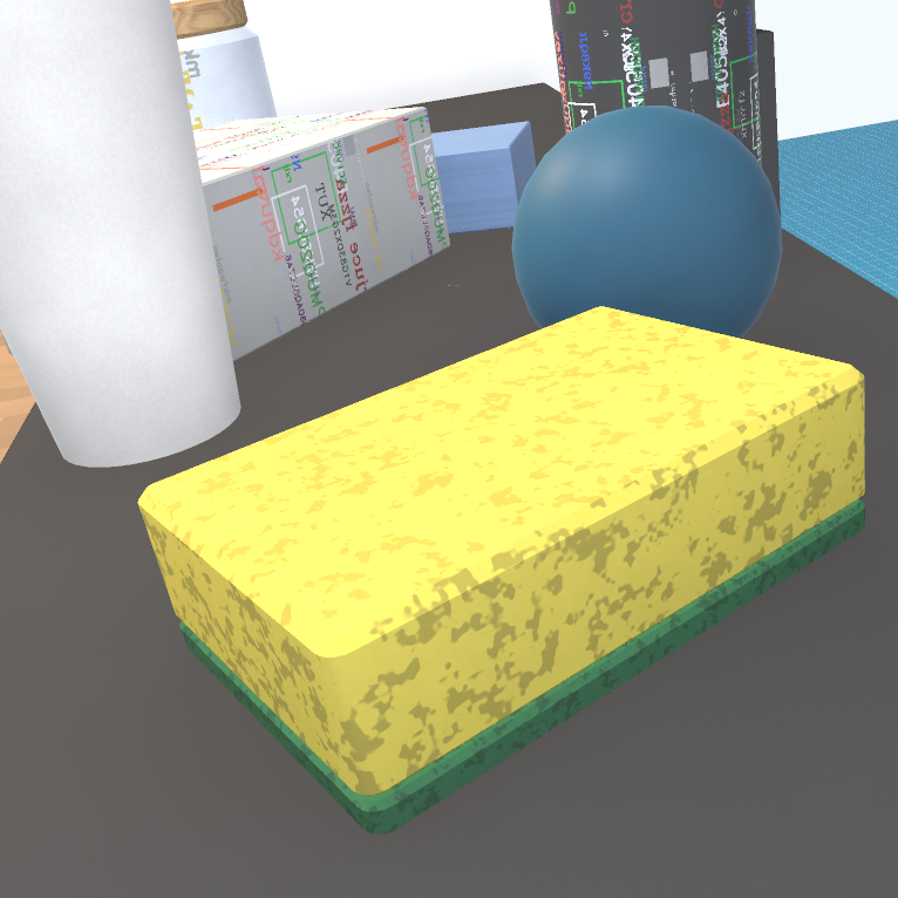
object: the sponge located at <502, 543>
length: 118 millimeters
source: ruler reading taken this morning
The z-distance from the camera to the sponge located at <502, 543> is 149 millimeters.
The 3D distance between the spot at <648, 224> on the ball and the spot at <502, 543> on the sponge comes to 113 millimeters.
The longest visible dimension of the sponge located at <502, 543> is 118 millimeters.
